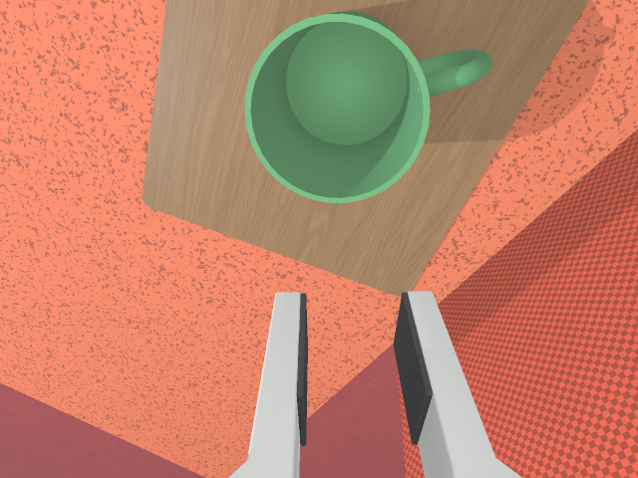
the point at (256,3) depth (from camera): 0.25 m
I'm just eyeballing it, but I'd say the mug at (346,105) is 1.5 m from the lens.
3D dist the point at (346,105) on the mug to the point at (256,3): 0.09 m
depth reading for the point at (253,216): 0.33 m
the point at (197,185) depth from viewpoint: 0.32 m
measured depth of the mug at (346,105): 0.28 m
